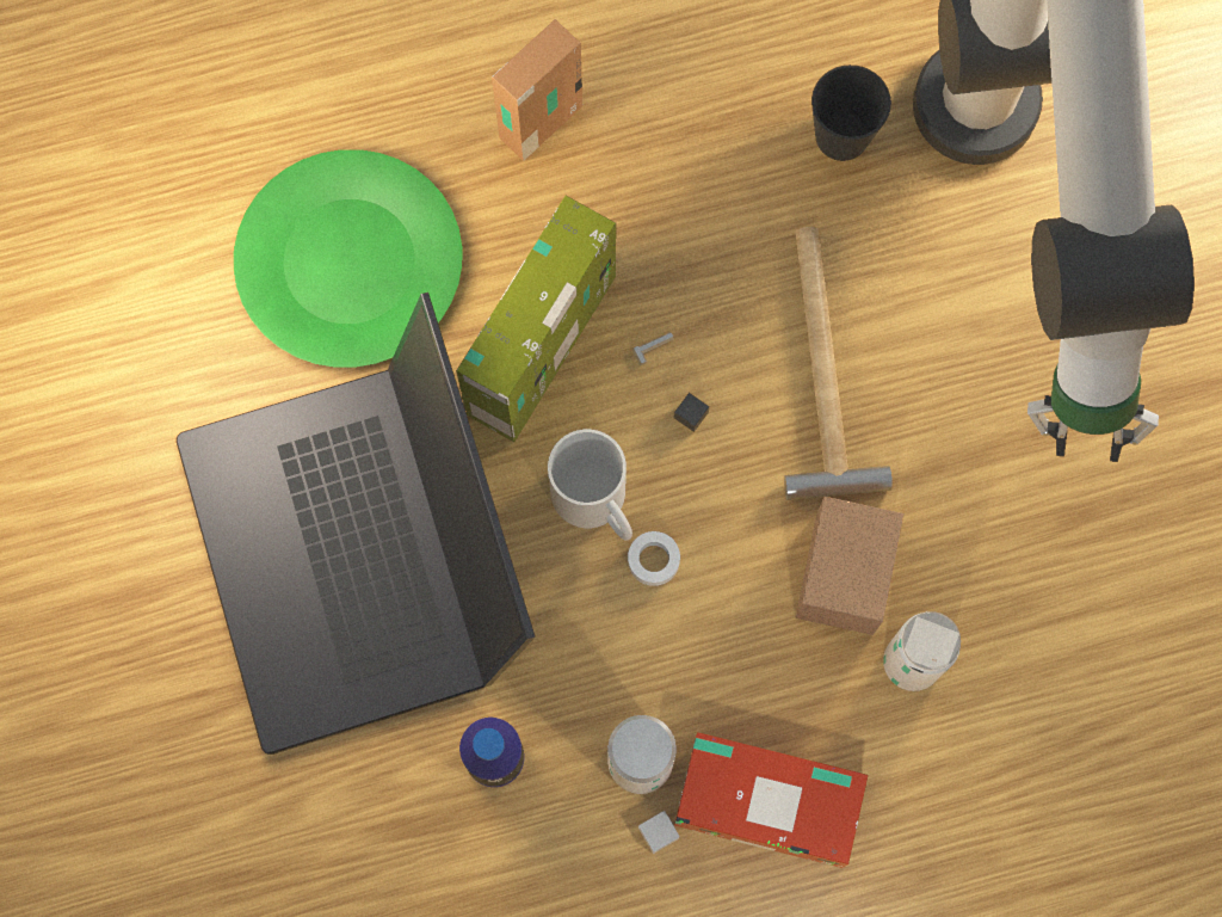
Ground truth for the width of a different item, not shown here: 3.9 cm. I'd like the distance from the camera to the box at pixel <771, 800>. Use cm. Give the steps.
True size: about 9.5 cm
Opposite edges: (760, 847), (783, 753)
Size in pixels = sqrt((783 - 760)^2 + (847 - 753)^2) = 97 px
Focal length: about 2240 px
Depth = focal length * true size / size in pixels = 2240 * 9.5 / 97 = 219.4 cm
